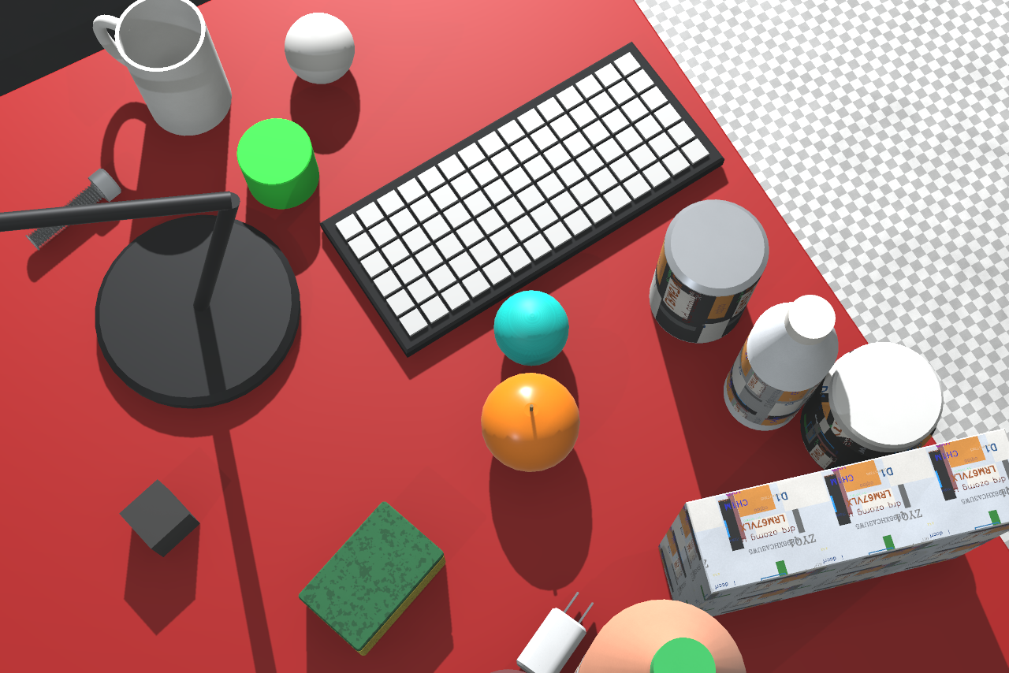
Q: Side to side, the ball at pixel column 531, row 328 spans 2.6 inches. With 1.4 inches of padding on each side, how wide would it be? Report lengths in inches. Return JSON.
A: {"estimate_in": 5.4}
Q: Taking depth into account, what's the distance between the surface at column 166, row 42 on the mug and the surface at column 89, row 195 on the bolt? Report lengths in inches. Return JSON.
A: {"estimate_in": 6.5}
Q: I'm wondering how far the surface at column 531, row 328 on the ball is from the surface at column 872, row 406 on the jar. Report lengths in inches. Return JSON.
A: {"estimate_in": 11.5}
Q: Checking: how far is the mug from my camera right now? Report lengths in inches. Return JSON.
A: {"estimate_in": 49.4}
